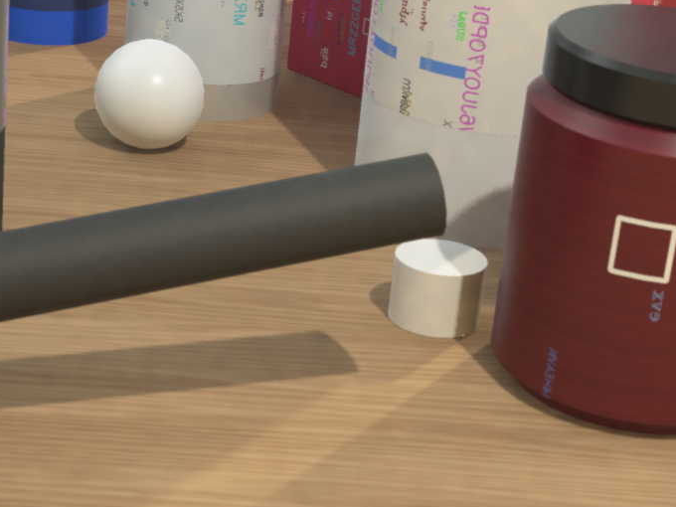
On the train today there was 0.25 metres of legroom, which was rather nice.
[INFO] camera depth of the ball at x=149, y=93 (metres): 0.631
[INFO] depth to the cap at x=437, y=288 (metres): 0.522
